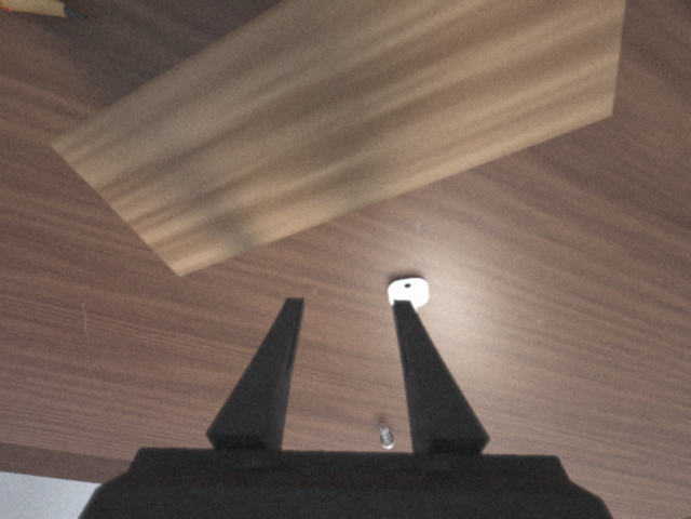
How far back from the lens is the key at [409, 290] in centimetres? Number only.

13.7

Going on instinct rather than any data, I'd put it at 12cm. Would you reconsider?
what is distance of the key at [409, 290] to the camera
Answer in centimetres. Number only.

13.7

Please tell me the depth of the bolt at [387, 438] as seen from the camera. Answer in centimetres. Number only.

22.1

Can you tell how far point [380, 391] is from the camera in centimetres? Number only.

19.7

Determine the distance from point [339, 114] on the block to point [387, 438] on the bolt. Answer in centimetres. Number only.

23.6

